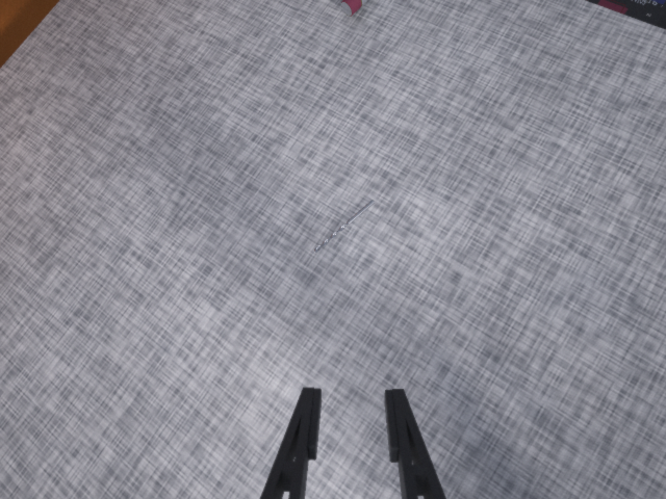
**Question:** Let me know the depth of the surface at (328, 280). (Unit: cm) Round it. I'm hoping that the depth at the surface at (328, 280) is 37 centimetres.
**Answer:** Its depth is about 29 centimetres.

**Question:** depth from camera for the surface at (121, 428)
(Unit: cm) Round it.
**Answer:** It's about 28 centimetres away.

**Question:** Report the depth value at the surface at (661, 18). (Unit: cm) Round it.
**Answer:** Maybe 115 centimetres.

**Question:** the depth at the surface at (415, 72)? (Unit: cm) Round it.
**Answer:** 32 centimetres or so.

